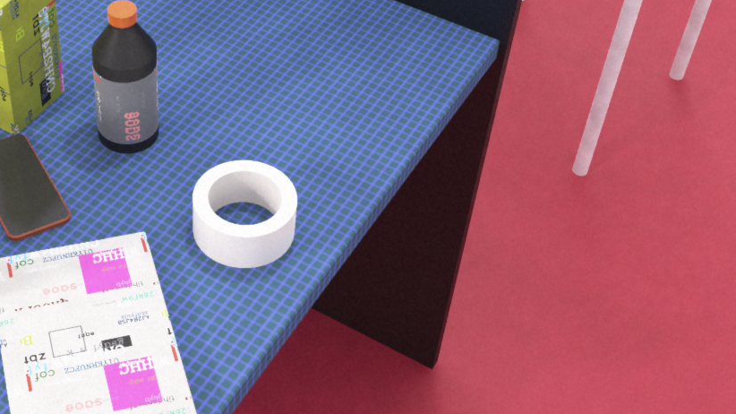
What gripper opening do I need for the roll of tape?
104 mm.
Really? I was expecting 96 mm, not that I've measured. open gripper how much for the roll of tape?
104 mm.
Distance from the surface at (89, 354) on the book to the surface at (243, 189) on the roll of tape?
259 mm.
